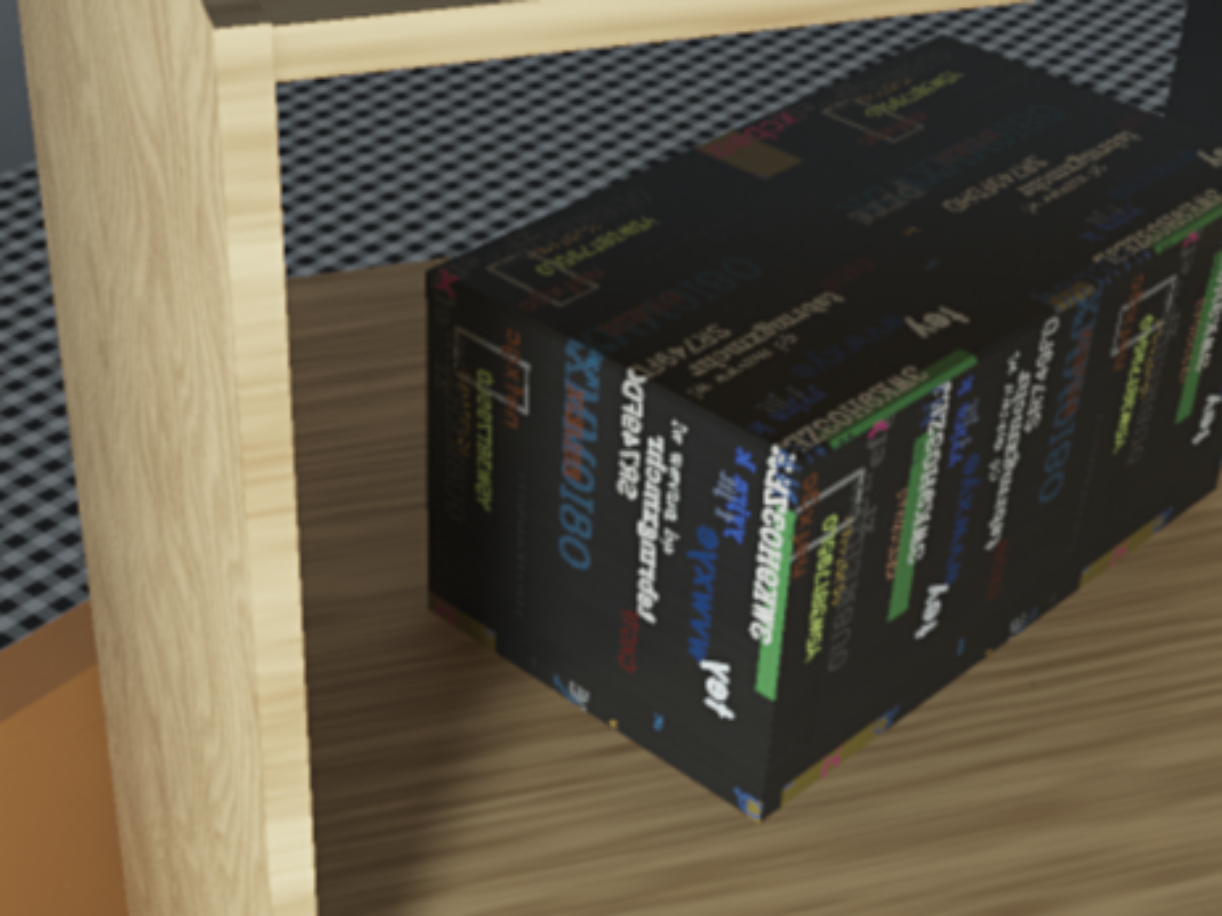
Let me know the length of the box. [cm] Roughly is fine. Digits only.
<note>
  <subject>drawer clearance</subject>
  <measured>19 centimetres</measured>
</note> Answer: 15
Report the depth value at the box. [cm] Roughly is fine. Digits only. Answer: 31
